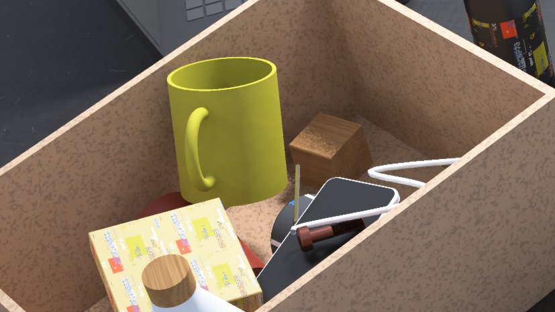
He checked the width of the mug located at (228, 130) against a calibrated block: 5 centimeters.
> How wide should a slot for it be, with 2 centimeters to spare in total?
7 centimeters
